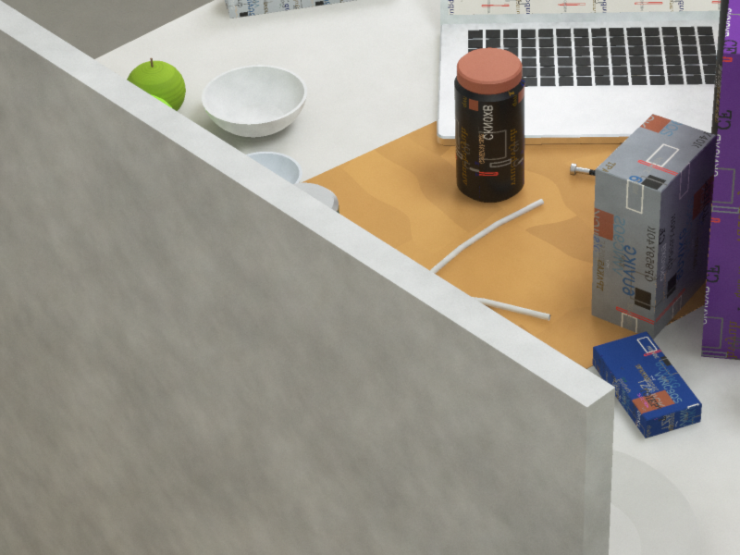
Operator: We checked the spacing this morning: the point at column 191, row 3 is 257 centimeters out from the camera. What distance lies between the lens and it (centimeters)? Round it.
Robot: 257 centimeters
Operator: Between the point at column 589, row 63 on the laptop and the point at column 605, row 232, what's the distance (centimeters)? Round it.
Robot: 30 centimeters
